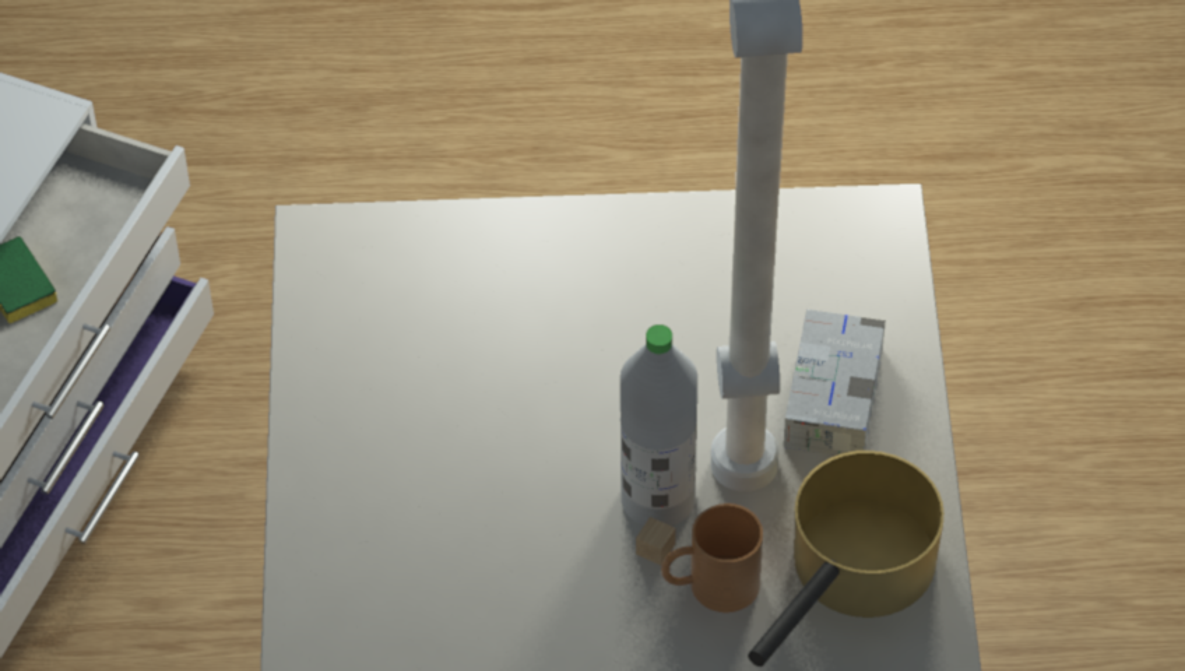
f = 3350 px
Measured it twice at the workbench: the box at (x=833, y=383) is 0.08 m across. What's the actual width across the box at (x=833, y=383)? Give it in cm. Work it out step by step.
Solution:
Physical size ≈ 8.0 cm, as given
There's nothing to calculate: the width is 8.0 cm.
